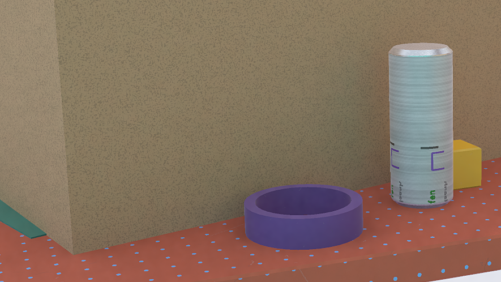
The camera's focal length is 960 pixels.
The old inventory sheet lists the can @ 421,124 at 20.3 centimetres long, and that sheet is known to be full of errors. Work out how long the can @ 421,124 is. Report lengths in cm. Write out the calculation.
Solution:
Distance ≈ 79.5 cm
Opposite edges: (420, 43), (421, 208)
Apparent size = √((421 - 420)² + (208 - 43)²) = 165 px
True size = distance · apparent size / focal length = 79.5 · 165 / 960 = 13.7 cm
